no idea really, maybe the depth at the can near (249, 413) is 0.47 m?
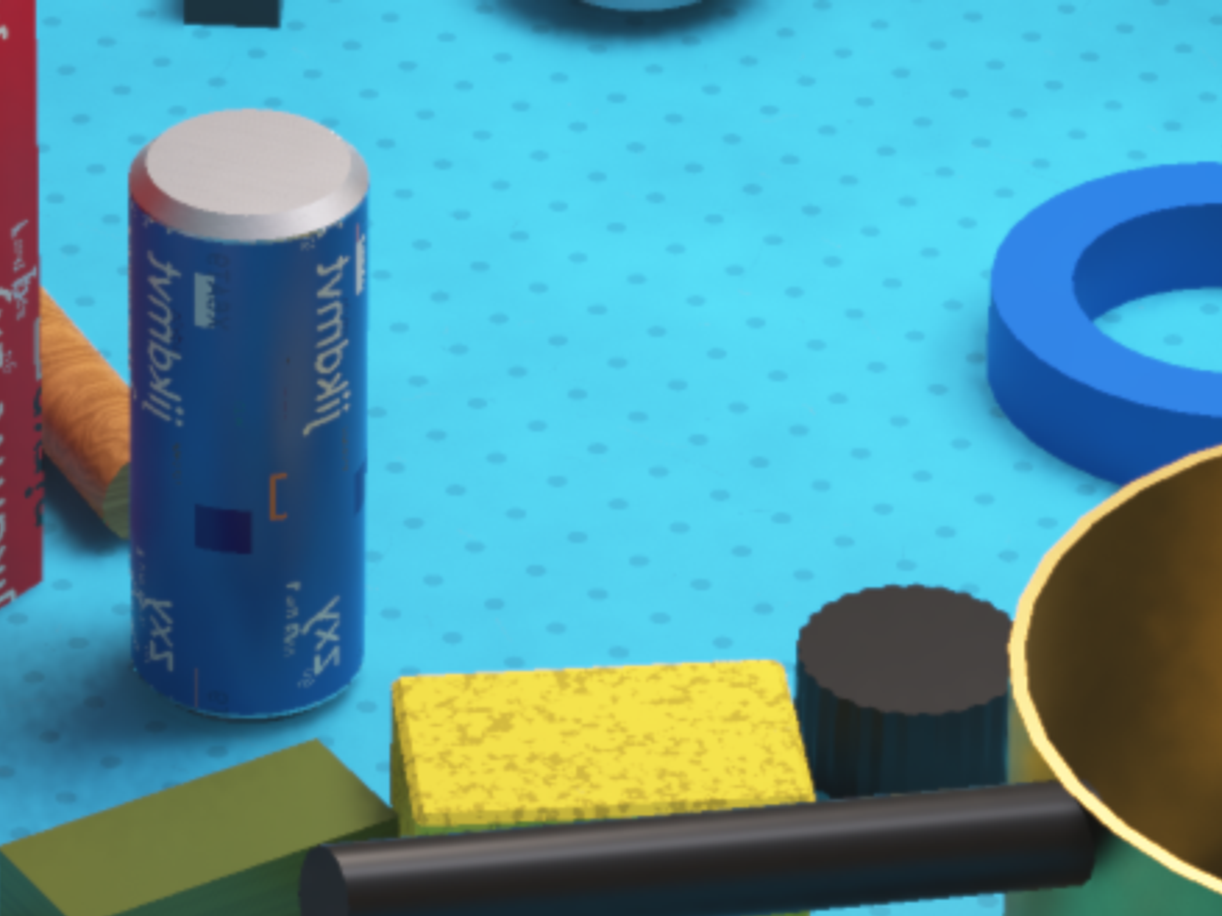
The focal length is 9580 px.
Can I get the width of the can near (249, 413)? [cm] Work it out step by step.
Depth ≈ 212.4 cm
Edge pixels: (129, 416), (366, 416)
Size in pixels = 366 − 129 = 237 px
Real size = depth × size in pixels ÷ focal length = 212.4 × 237 ÷ 9580 = 5.3 cm
